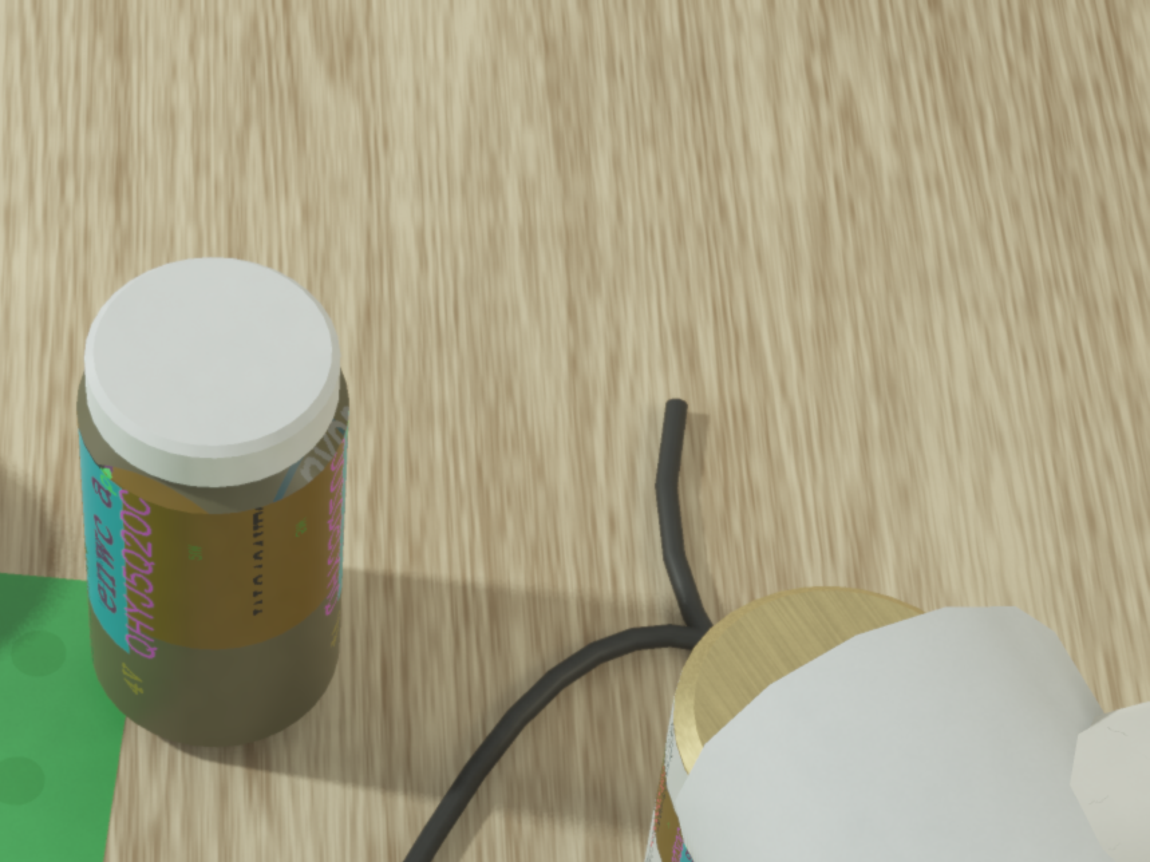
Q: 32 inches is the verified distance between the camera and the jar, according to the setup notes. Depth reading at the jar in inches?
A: 32
